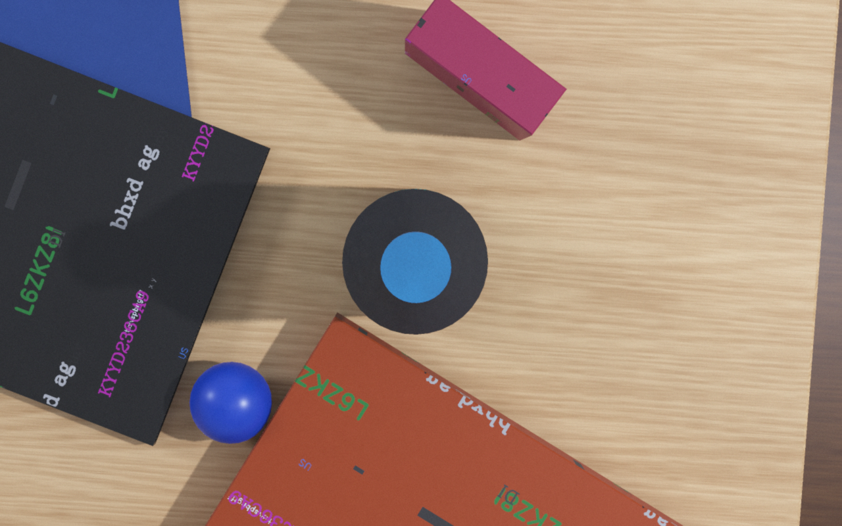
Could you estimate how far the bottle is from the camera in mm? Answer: 714 mm
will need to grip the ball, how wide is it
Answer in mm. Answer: 41 mm
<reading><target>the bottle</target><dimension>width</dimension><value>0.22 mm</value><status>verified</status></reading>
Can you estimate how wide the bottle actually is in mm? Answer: Roughly 66 mm. The 0.22 mm figure must have the wrong number or unit.
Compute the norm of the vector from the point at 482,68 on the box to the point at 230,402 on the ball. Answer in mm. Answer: 215 mm
